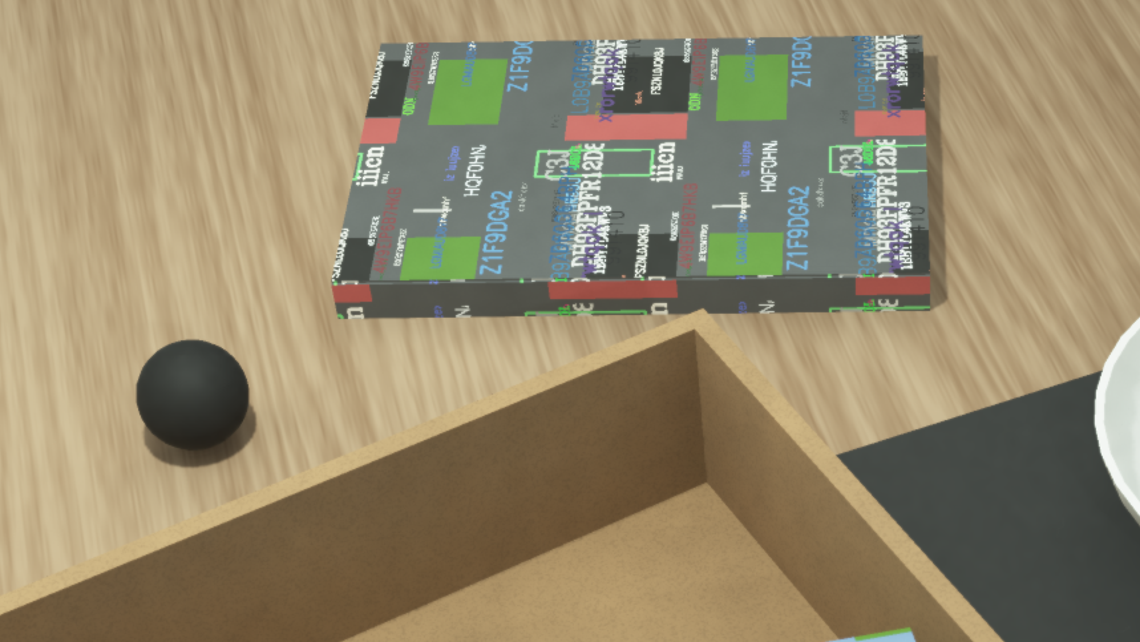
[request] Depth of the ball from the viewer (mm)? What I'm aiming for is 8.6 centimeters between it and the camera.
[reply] Roughly 954 mm from the viewpoint.
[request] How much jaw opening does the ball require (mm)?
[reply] Around 39 mm across.
